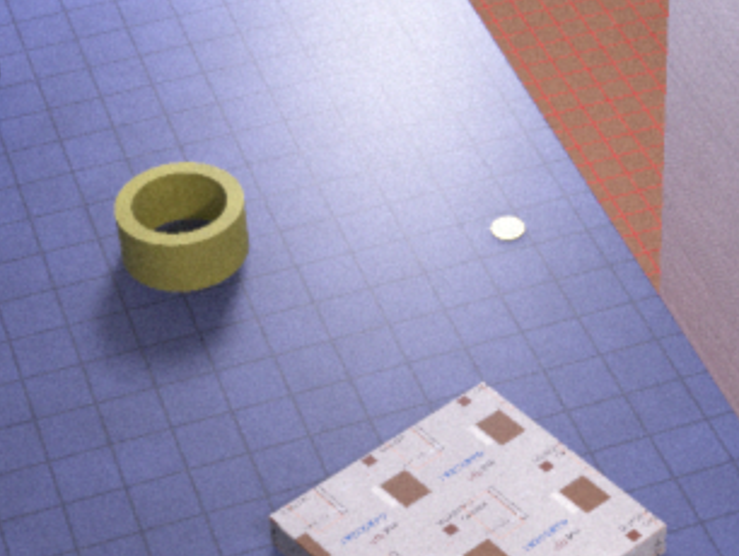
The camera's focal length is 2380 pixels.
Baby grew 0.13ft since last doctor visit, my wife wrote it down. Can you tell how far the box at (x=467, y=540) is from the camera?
About 5.3ft.
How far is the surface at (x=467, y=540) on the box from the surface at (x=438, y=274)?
I get 1ft.
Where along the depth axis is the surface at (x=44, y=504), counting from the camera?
The surface at (x=44, y=504) sits about 5.6ft away.
